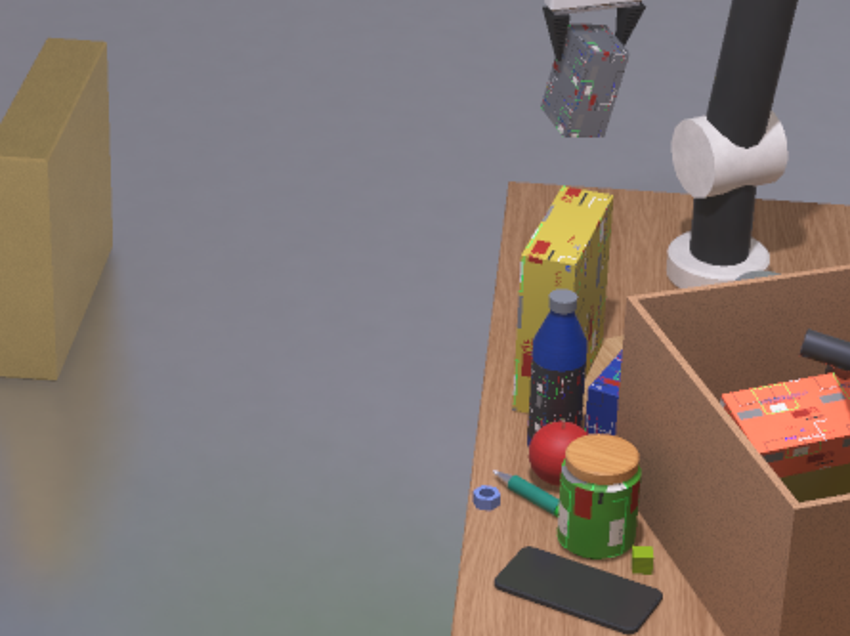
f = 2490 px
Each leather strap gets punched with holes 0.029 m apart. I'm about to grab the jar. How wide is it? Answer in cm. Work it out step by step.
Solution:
Depth ≈ 251.4 cm
Endpoints: (561, 493), (637, 500)
Apparent size = sqrt((637 - 561)^2 + (500 - 493)^2) = 76 px
Physical size = depth * apparent size / focal length = 251.4 * 76 / 2490 = 7.7 cm
